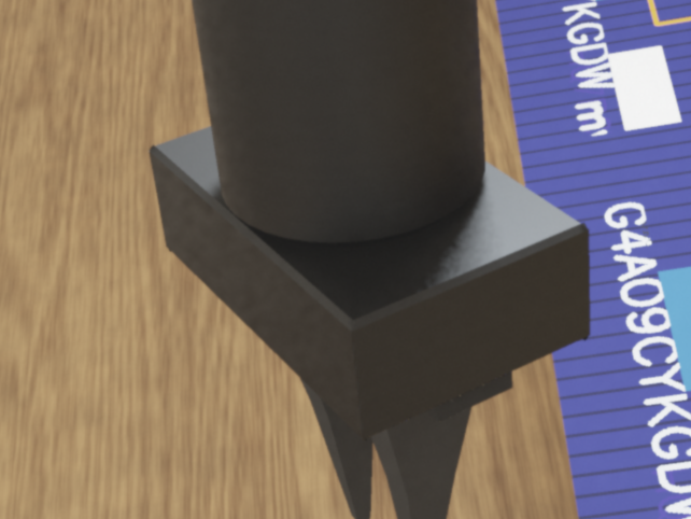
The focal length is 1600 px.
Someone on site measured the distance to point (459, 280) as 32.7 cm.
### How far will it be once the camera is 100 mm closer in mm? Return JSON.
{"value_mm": 227}

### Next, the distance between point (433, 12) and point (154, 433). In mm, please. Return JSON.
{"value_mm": 1533}

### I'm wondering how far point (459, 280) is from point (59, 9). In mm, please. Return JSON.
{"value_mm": 2137}

